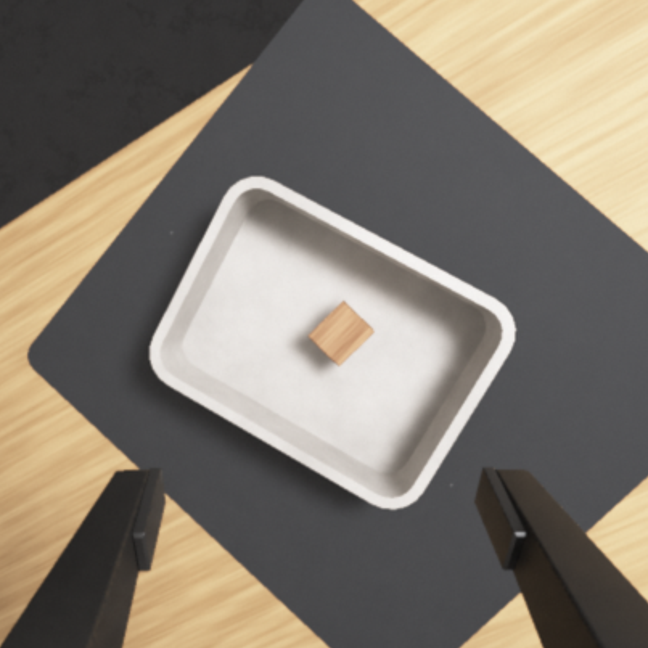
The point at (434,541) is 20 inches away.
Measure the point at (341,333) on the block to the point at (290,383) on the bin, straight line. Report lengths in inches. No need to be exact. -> 3 inches
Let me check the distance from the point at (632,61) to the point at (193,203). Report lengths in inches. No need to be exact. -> 15 inches
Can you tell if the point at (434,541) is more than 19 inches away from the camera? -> yes
